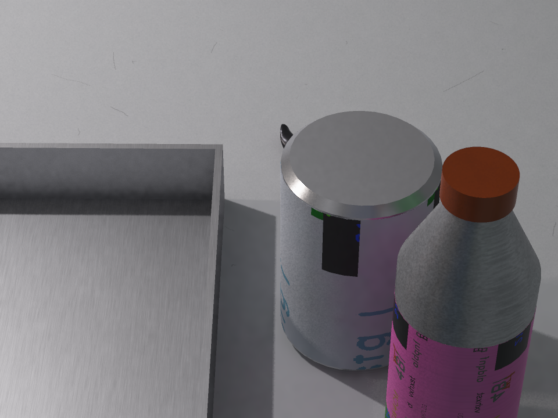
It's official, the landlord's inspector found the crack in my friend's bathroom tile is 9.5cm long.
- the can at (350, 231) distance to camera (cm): 64.7
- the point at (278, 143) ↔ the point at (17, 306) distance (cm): 18.7
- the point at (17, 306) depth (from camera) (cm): 74.3
